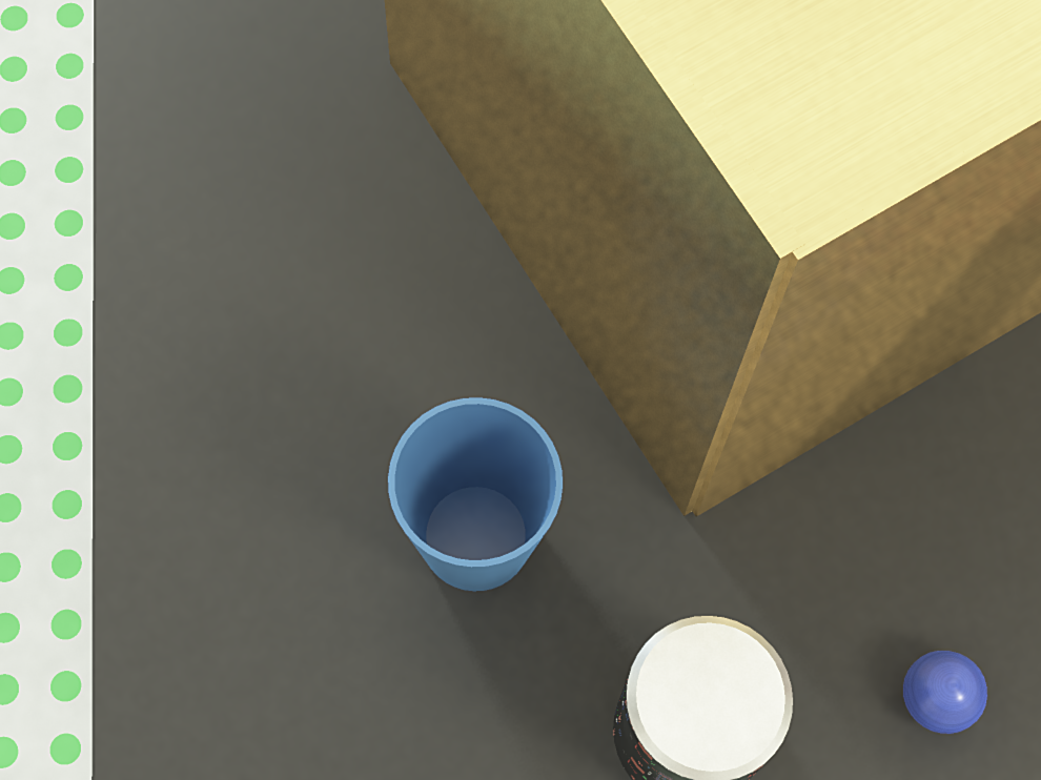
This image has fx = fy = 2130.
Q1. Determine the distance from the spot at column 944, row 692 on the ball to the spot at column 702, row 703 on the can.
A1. 14.3 centimetres

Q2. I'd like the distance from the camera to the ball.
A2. 101.5 centimetres

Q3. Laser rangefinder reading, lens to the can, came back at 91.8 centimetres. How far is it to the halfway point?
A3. 45.9 centimetres

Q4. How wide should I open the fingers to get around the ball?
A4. 3.8 centimetres

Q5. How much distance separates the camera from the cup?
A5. 105.7 centimetres

